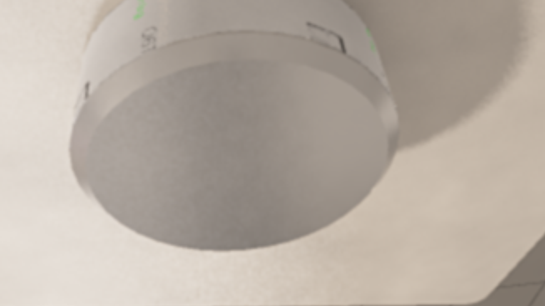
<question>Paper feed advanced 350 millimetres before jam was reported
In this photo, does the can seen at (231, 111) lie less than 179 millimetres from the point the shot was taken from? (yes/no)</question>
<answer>Yes</answer>
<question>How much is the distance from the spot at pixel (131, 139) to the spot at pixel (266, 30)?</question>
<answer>42 millimetres</answer>
